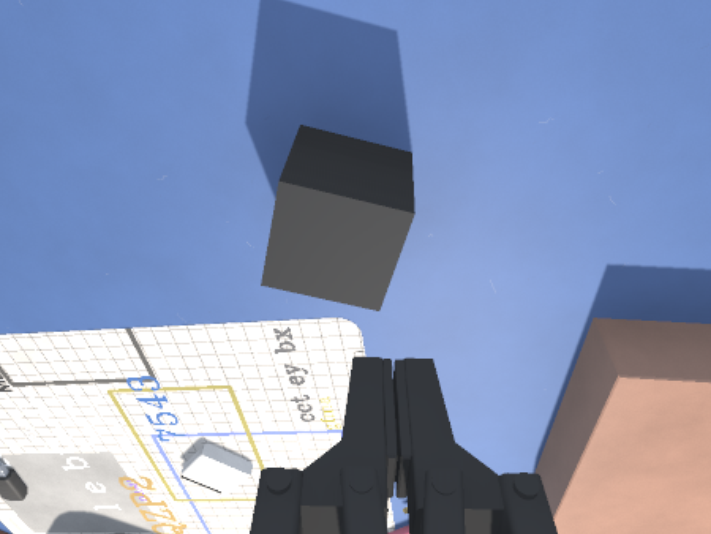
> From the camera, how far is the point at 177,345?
315mm
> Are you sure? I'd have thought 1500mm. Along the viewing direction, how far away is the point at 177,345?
315mm
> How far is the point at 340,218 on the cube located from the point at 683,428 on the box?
213mm
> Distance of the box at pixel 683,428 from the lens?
269mm
